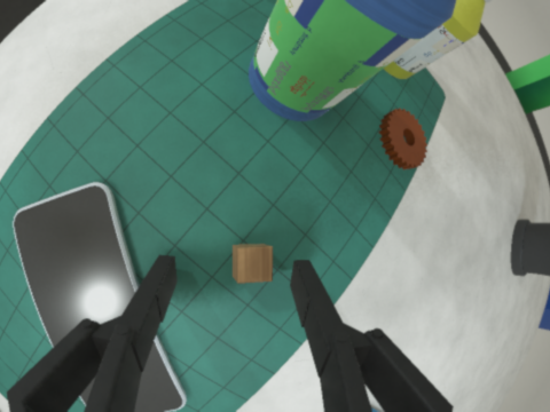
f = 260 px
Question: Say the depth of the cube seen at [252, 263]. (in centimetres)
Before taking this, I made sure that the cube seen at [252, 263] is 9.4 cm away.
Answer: 9.4 cm.

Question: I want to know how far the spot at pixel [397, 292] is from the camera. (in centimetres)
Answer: 13.4 cm.

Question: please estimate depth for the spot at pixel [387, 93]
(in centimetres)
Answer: 14.1 cm.

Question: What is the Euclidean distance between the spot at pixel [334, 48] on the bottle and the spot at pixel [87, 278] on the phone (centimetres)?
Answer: 12 cm.

